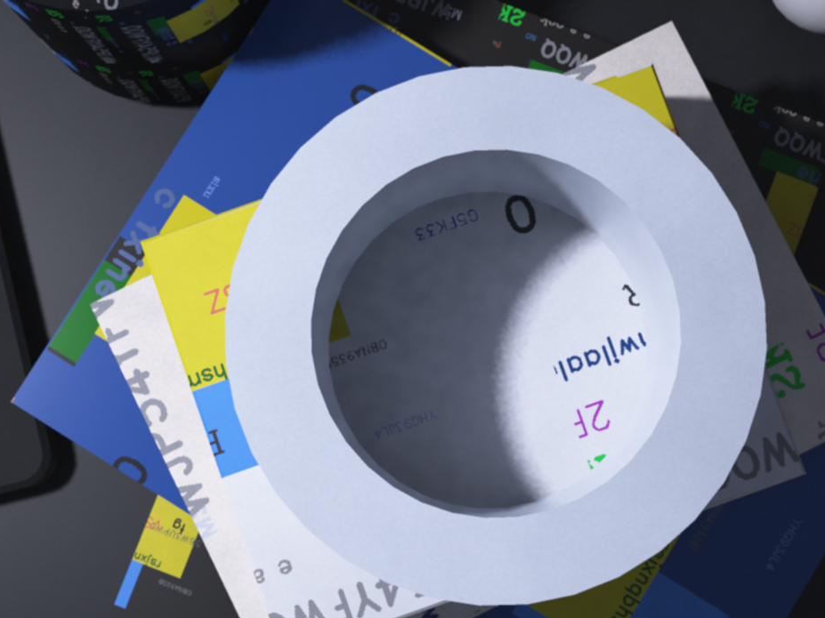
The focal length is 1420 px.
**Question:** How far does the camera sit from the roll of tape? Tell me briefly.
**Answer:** Roughly 301 millimetres.

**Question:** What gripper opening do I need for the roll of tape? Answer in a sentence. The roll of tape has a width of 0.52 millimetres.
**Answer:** It looks closer to 111 millimetres, so I'd double-check that 0.52 millimetres.

